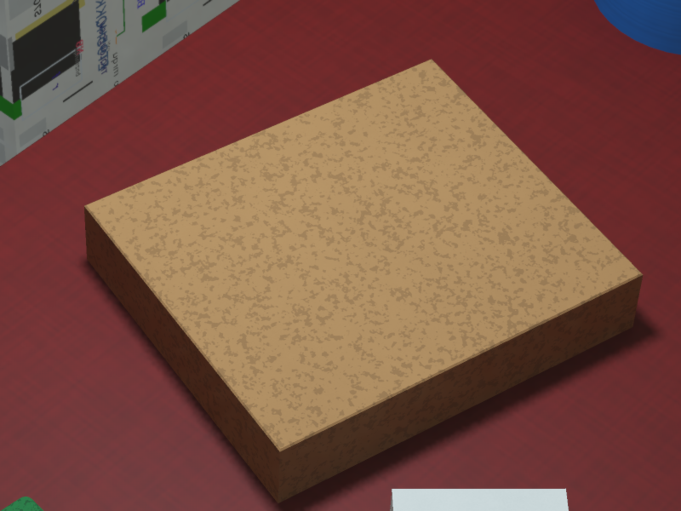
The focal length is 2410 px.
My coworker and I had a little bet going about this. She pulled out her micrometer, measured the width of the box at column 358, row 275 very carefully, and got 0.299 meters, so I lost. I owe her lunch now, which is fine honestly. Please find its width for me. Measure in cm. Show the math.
Actual span = 29.9 cm (your figure)
There's nothing to calculate: the width is 29.9 cm.
